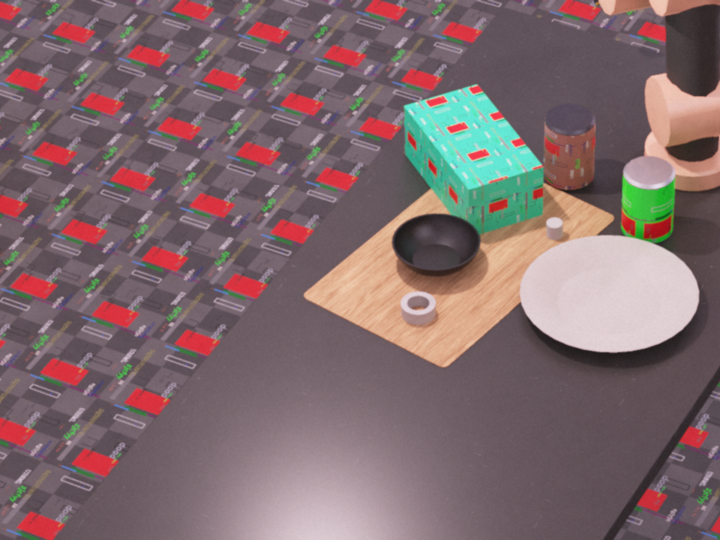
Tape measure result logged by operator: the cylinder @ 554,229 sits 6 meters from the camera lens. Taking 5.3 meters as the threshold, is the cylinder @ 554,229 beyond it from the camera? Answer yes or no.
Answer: Yes
